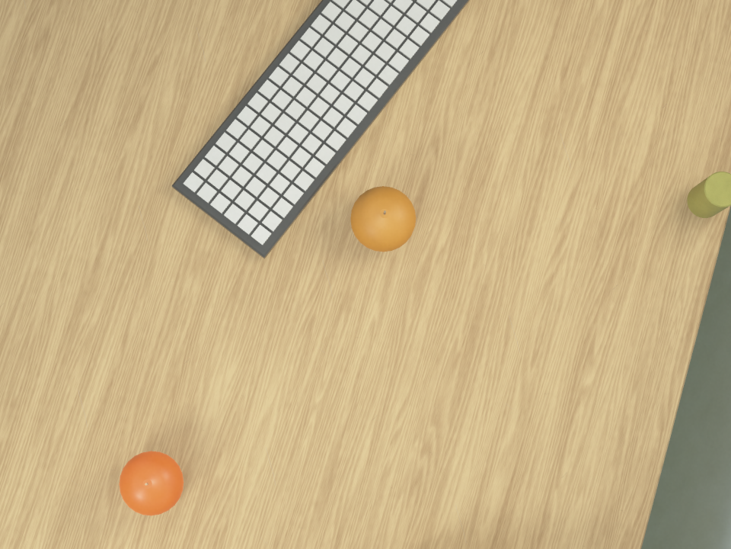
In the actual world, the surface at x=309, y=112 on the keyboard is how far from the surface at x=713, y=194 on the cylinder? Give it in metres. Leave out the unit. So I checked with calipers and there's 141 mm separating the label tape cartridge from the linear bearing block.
0.44

